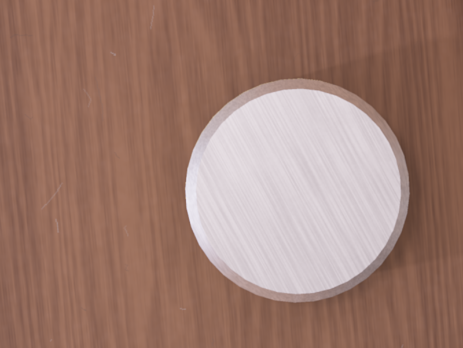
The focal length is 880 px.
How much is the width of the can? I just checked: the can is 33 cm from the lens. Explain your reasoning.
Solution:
Depth: about 33.0 cm (as stated)
Opposite edges: (218, 269), (376, 111)
Span in pixels = sqrt((376 - 218)^2 + (269 - 111)^2) = 223 px
Real span = depth * span in pixels / focal length = 33.0 * 223 / 880 = 8.4 cm
